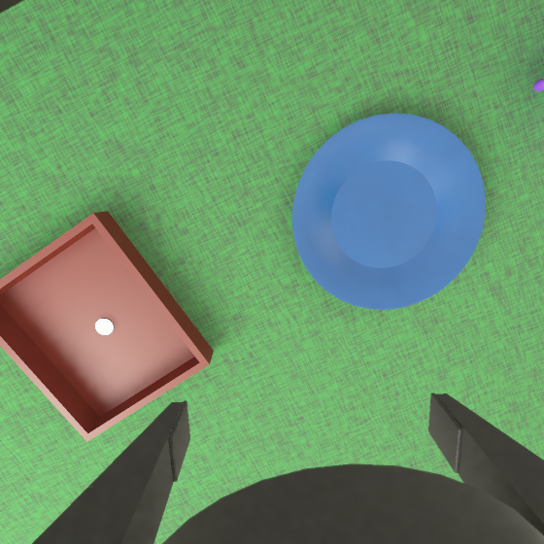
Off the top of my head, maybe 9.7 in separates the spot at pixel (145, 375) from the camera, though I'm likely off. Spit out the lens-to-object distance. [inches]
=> 16.6
